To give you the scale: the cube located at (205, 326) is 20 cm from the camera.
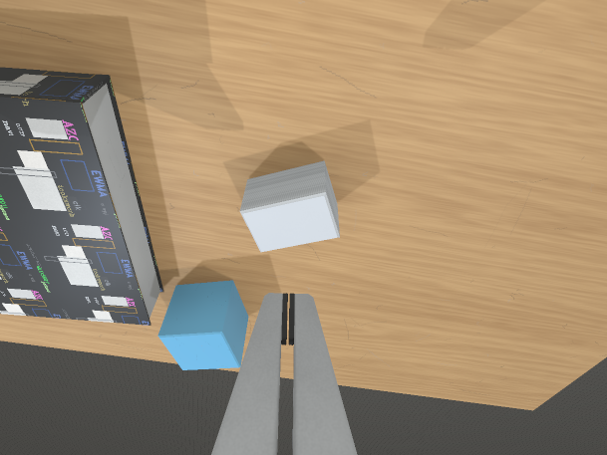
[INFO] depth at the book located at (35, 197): 15 cm
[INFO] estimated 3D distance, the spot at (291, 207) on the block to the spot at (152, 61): 8 cm
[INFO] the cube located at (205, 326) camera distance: 20 cm
